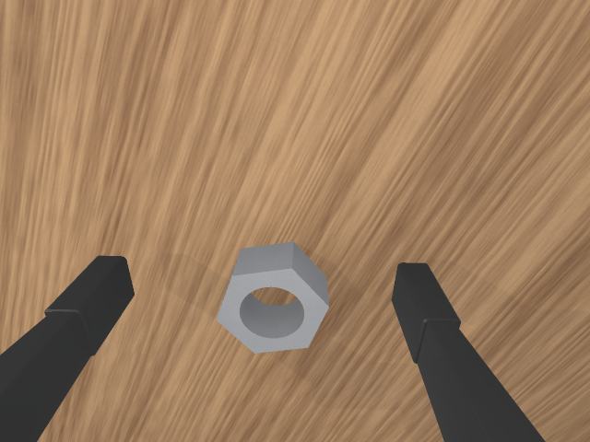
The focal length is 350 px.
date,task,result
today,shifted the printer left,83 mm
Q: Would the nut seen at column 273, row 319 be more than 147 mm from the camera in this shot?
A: no
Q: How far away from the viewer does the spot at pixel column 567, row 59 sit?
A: approximately 94 mm
